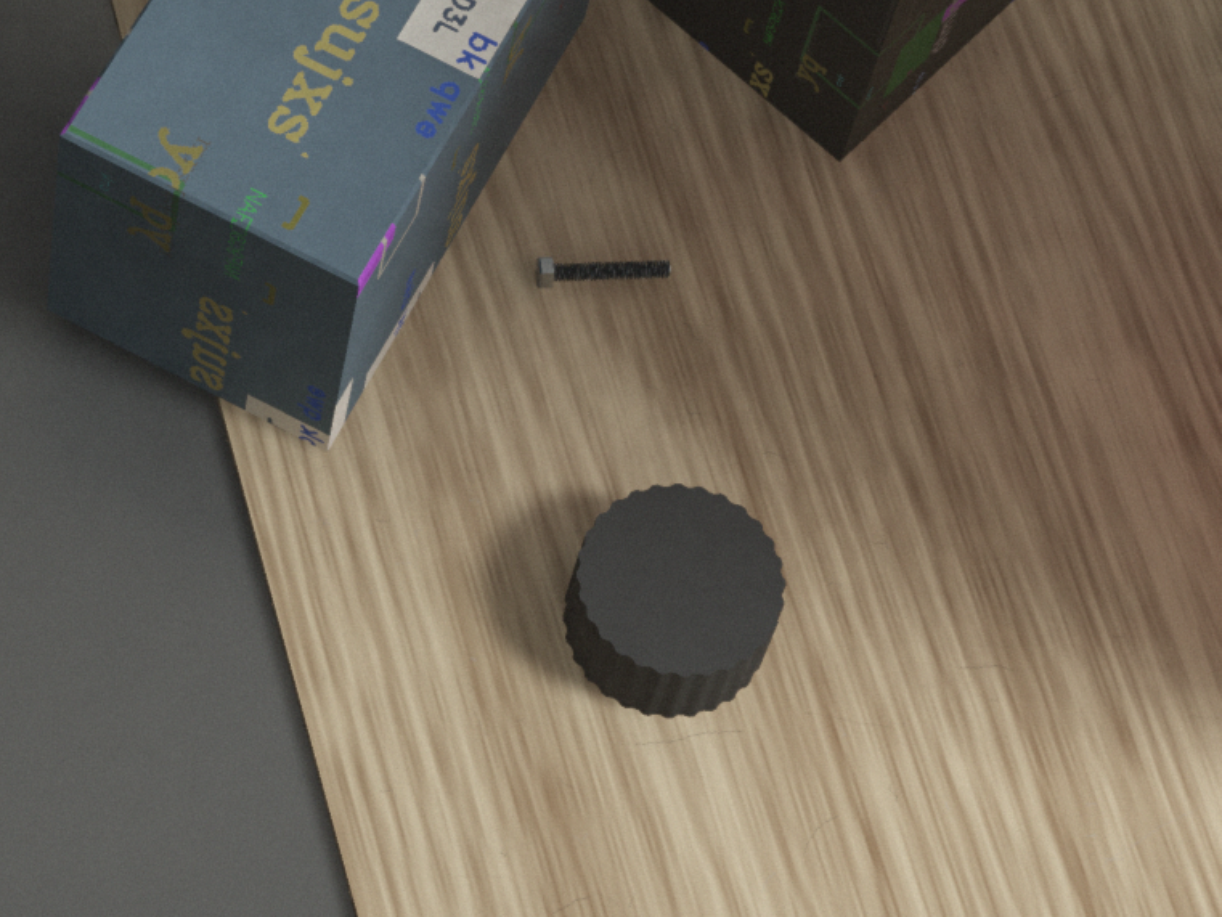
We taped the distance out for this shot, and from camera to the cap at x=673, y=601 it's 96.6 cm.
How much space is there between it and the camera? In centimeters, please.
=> 96.6 cm
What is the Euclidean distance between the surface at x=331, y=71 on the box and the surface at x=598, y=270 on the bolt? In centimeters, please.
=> 9.8 cm
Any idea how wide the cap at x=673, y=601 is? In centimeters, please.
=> 4.3 cm
